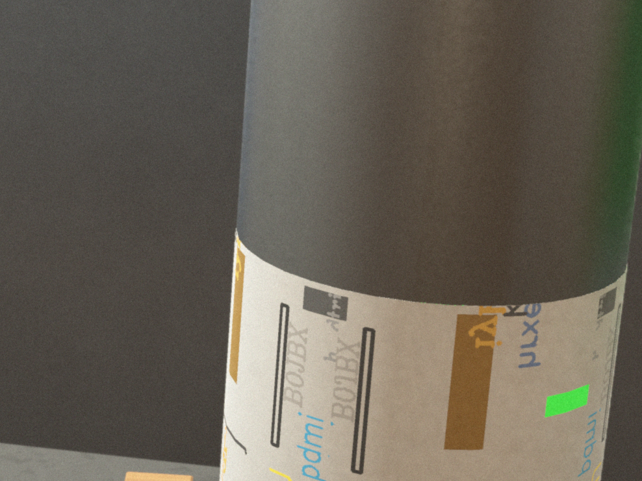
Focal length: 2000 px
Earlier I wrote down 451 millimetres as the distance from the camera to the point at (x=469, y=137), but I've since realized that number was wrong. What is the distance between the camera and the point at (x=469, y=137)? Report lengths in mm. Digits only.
398

